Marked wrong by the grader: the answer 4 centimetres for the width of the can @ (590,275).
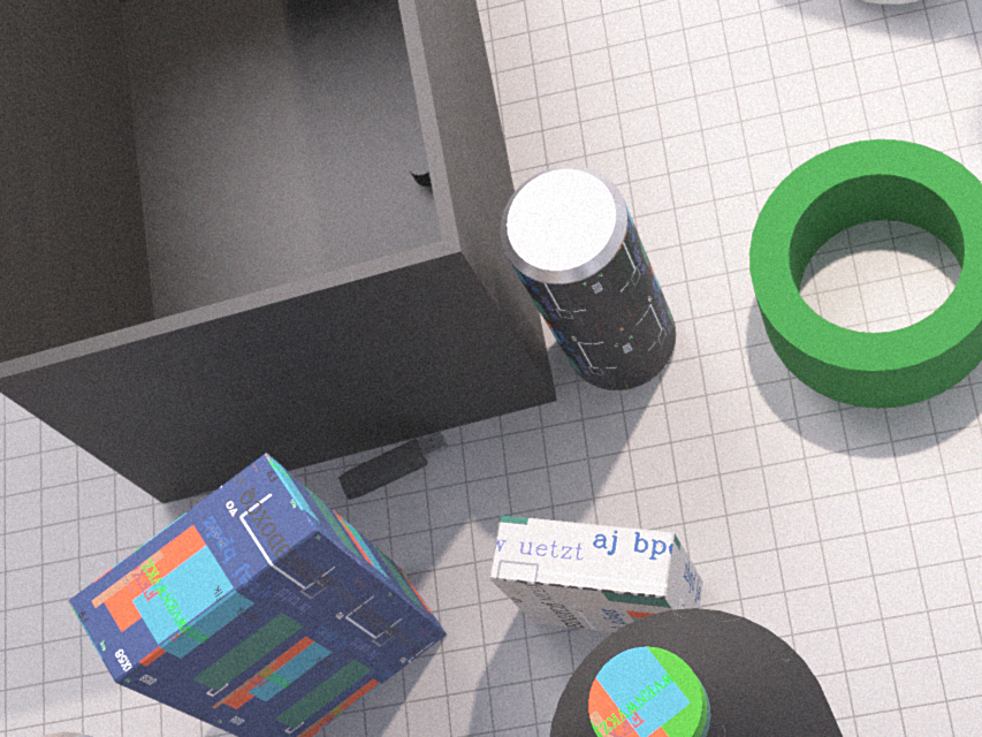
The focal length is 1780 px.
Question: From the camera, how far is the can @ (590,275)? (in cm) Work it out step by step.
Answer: Real size ≈ 5.0 cm
Opposite edges: (537, 305), (645, 251)
Size in the image = √((645 - 537)² + (305 - 251)²) = 121 px
Distance from the camera = focal length × real size / size in the image = 1780 × 5.0 / 121 = 73.6 cm
